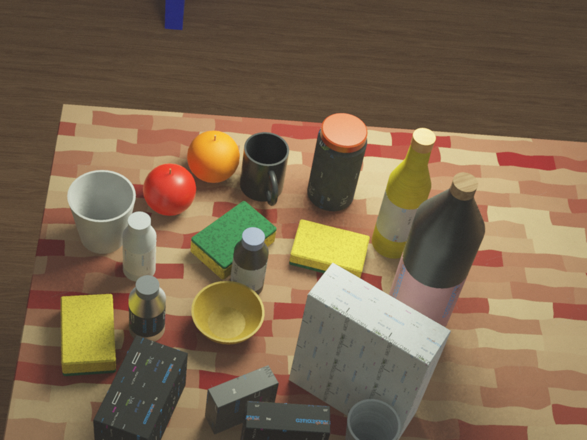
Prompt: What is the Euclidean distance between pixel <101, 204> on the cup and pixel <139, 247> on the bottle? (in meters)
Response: about 0.13 m

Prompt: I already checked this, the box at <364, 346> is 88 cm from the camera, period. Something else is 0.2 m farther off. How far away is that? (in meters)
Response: 1.08 m

